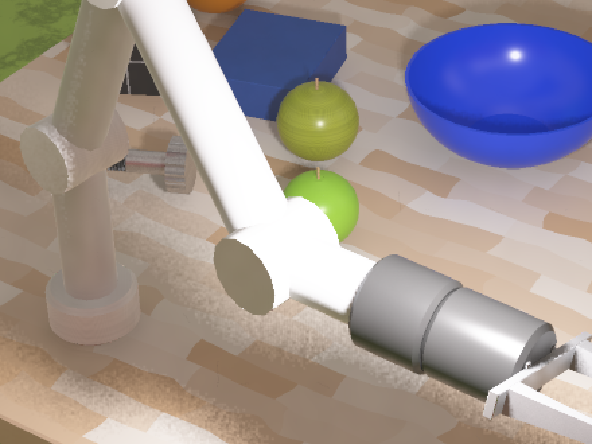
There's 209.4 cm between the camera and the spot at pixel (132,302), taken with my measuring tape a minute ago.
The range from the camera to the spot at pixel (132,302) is 209.4 cm.
